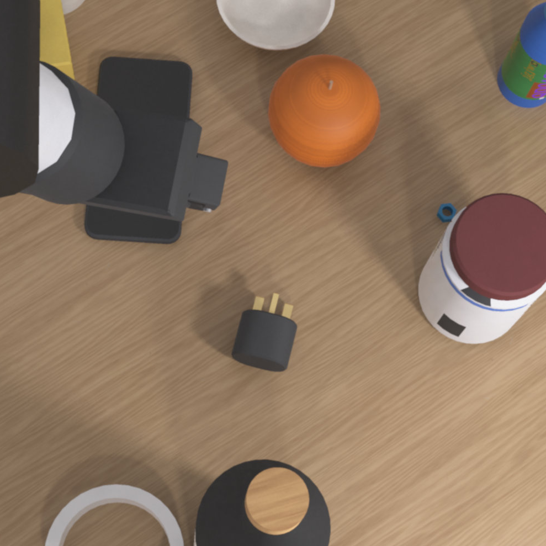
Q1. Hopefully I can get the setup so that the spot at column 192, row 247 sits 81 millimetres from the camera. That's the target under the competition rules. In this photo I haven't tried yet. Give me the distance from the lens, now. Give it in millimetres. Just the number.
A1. 964

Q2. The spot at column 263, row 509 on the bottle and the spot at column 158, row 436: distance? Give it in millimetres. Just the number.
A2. 319

